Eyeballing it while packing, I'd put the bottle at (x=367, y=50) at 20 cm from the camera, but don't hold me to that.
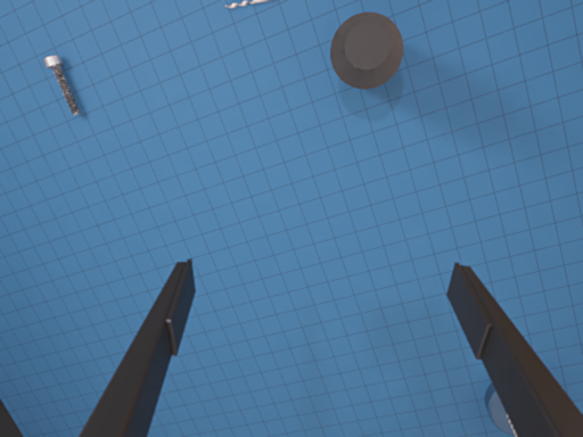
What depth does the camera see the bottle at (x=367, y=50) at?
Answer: 29 cm
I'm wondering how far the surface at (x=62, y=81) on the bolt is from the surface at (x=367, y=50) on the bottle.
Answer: 39 cm
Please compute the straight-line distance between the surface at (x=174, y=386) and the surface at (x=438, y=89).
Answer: 54 cm
